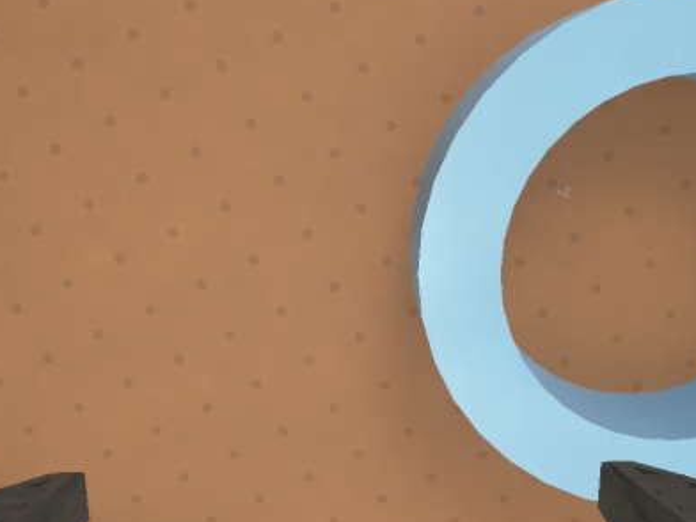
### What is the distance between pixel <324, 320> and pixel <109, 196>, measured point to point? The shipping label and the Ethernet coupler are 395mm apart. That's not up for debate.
approximately 57mm

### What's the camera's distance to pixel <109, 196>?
approximately 163mm

